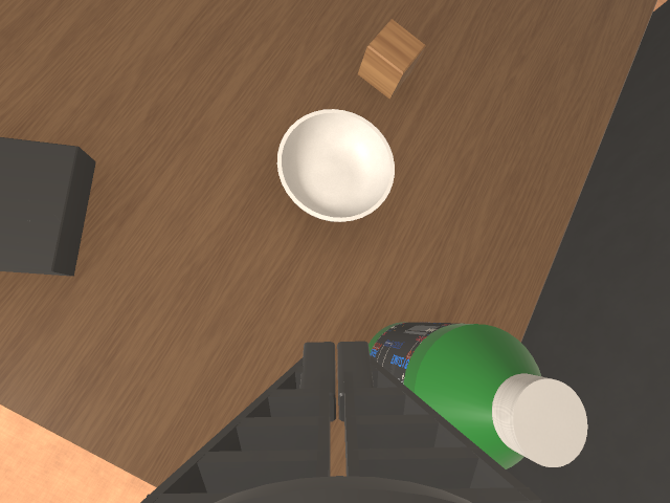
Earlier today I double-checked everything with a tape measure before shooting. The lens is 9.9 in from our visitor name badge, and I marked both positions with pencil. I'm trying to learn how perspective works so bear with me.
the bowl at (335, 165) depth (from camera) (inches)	11.4
